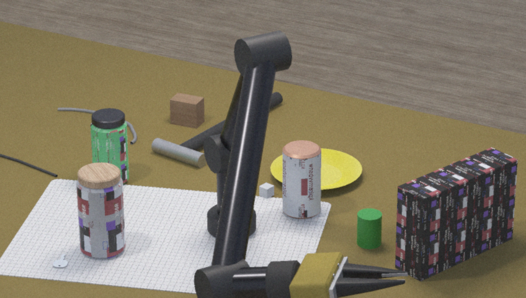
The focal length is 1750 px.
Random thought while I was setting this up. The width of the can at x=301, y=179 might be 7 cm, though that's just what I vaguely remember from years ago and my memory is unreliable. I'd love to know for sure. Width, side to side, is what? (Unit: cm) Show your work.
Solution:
Distance from the camera ≈ 297.1 cm
Endpoints: (282, 179), (320, 179)
Size in pixels = 320 - 282 = 38 px
True size = distance from the camera · size in pixels / focal length = 297.1 · 38 / 1750 = 6.5 cm
